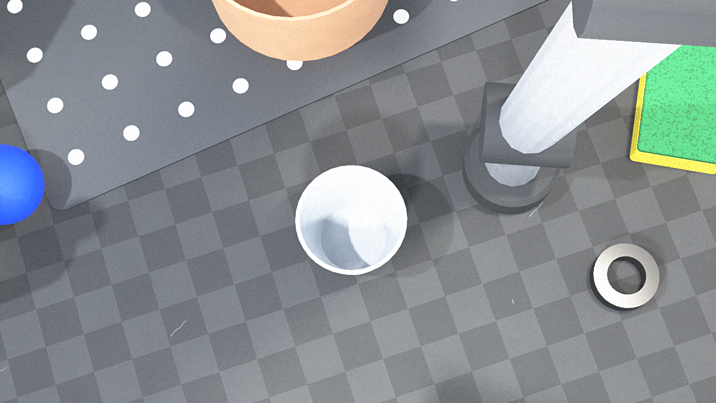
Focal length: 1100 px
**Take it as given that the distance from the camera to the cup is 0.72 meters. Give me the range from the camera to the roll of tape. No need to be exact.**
Roughly 0.7 meters.

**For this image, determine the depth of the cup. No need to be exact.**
0.72 meters.

